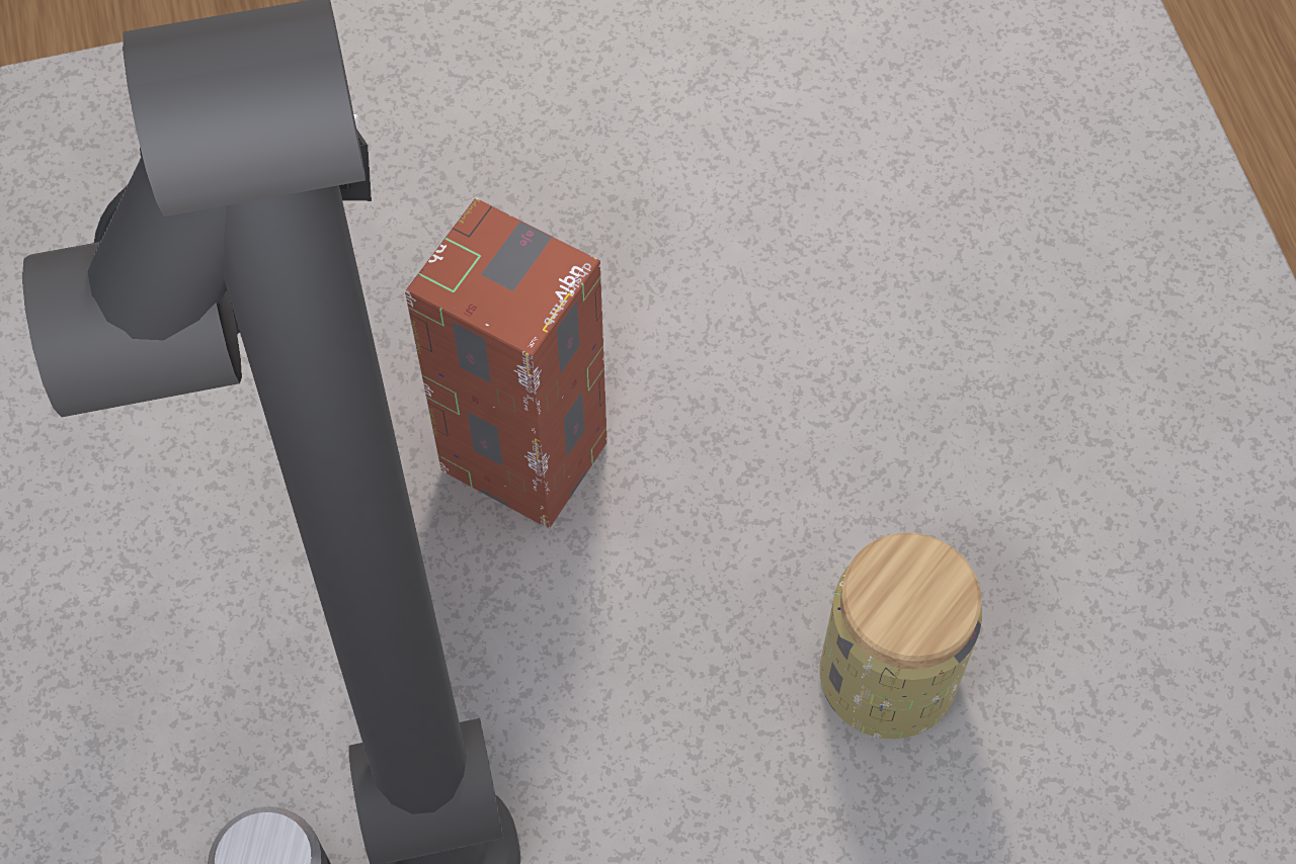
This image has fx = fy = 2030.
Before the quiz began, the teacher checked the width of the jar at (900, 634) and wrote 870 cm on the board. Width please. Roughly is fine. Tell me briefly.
870 cm can't be right. It looks like about 7 cm.

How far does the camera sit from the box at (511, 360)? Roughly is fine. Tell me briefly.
101 cm from the camera.

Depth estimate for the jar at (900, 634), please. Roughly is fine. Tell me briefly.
Somewhere near 102 cm.

